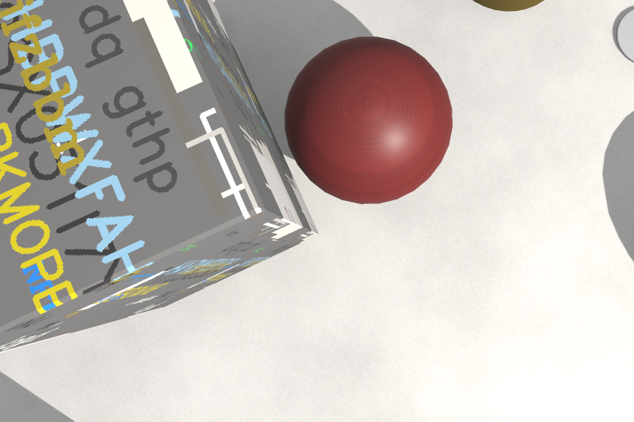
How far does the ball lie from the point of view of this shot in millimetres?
238 millimetres

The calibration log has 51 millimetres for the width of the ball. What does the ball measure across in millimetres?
51 millimetres

